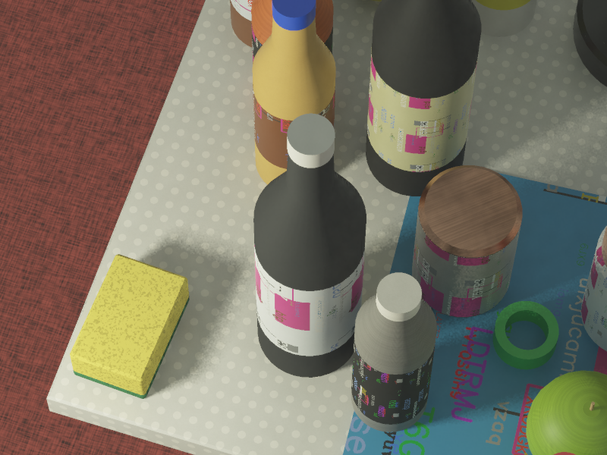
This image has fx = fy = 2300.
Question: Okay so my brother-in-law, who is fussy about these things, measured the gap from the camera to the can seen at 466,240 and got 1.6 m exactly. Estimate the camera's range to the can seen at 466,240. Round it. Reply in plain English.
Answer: The stated value is 1.6 m.

